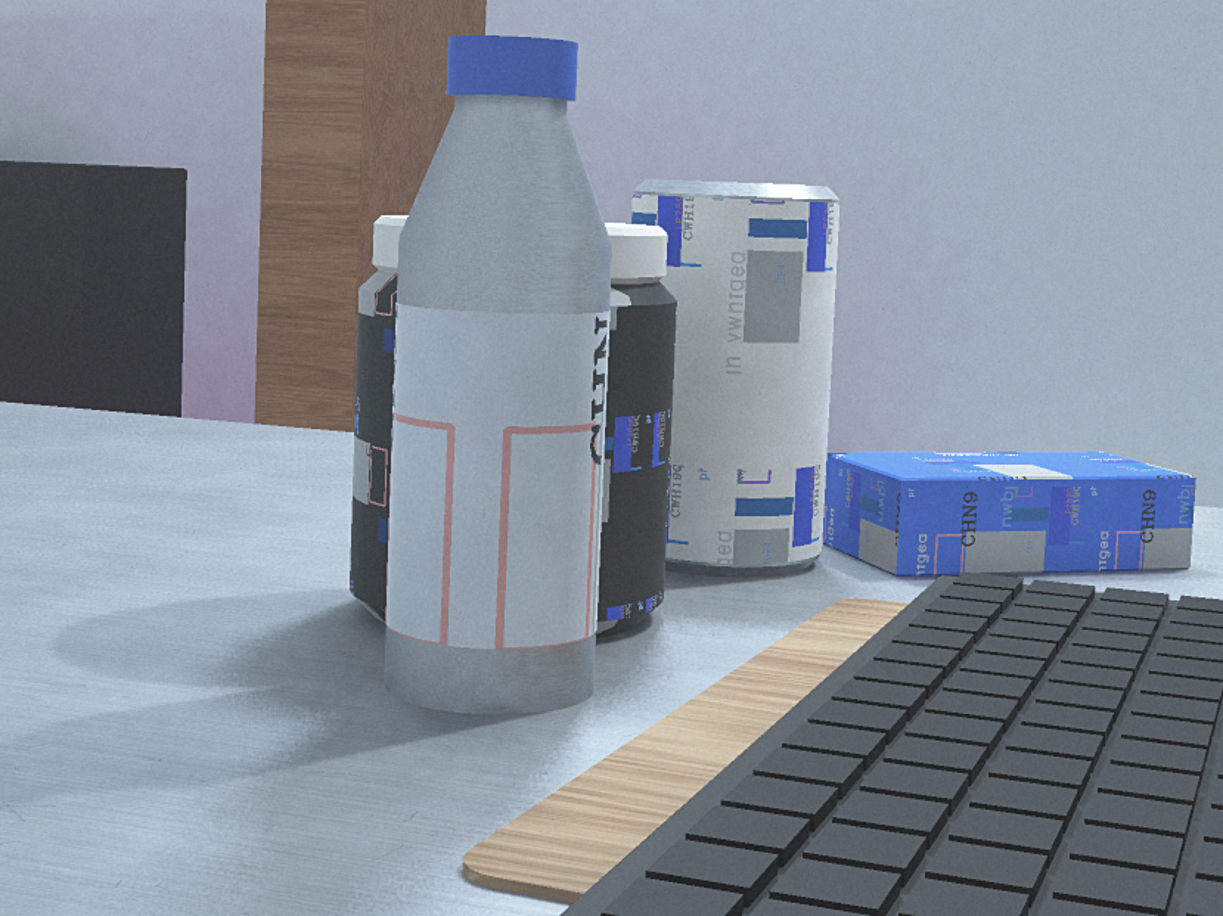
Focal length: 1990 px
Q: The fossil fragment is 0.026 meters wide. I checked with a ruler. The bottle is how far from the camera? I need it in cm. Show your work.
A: True size ≈ 4.9 cm
Endpoints: (393, 371), (607, 378)
Apparent size = √((607 - 393)² + (378 - 371)²) = 214 px
Depth = focal length × true size / apparent size = 1990 × 4.9 / 214 = 45.6 cm
